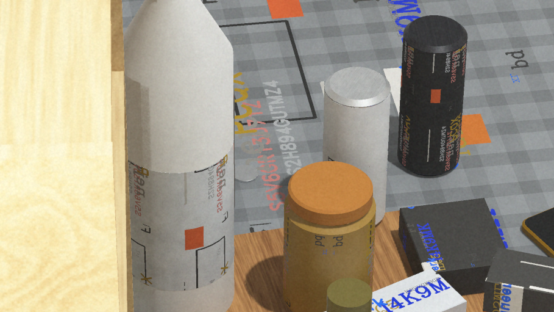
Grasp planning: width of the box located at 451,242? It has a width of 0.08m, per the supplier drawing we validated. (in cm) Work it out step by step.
True size = 8.0 cm (from the question)
There's nothing to calculate: the width is 8.0 cm.
